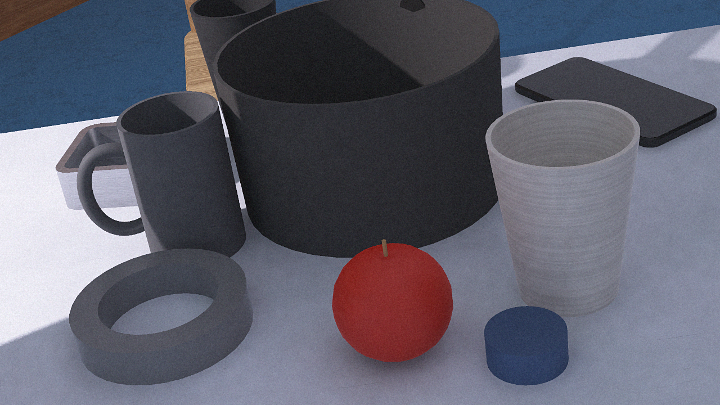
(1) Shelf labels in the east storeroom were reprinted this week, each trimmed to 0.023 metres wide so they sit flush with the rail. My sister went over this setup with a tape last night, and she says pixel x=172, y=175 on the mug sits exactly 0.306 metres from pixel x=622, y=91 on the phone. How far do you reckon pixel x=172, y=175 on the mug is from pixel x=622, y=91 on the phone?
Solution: 0.306 metres
